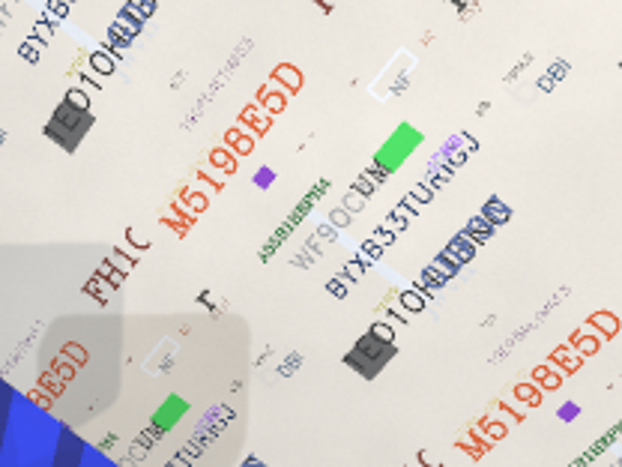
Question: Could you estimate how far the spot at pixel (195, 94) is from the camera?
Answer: 17.2 cm.

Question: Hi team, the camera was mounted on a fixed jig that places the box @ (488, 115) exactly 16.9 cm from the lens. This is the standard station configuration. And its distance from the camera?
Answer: 16.9 cm.

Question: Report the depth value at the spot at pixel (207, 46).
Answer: 16.9 cm.

